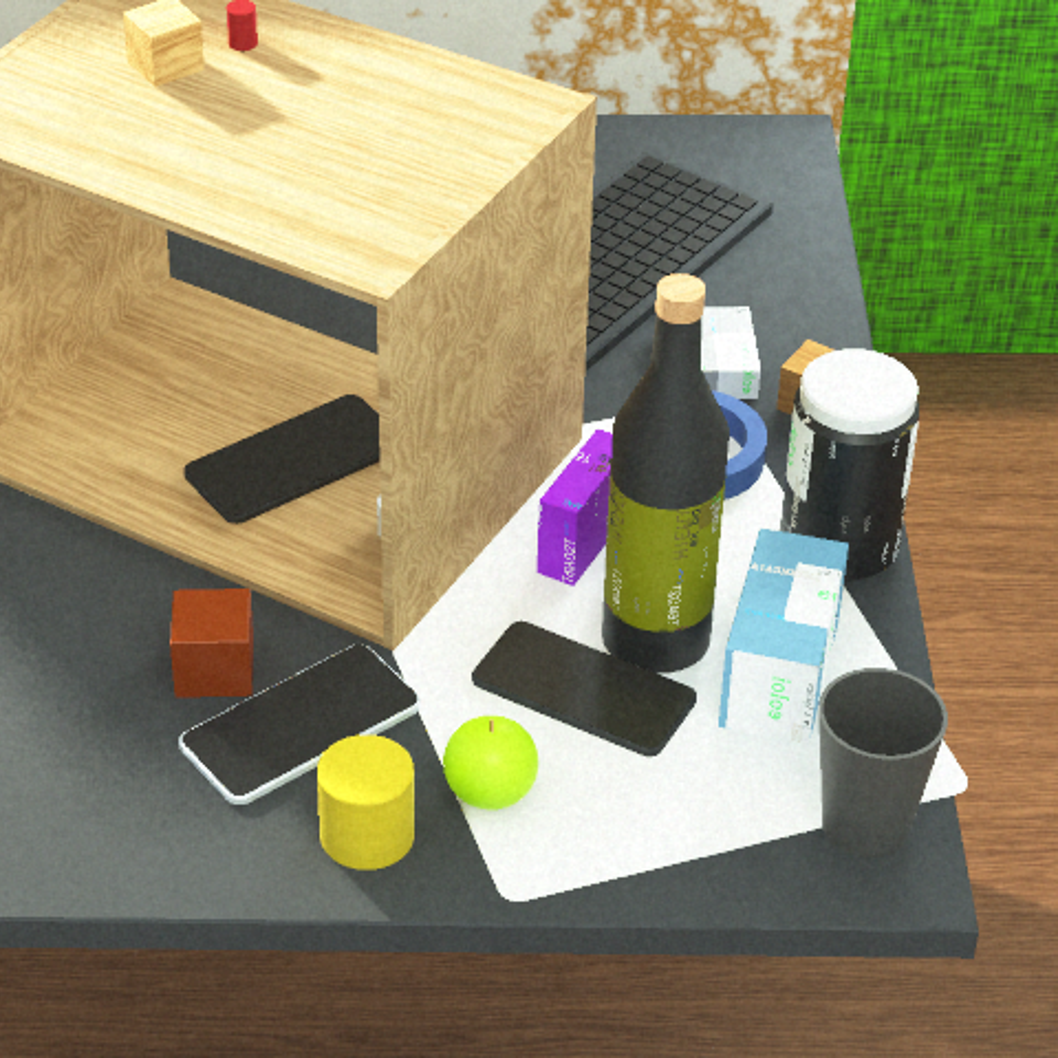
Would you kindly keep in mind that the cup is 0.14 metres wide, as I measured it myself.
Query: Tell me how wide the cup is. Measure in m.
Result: 0.14 metres
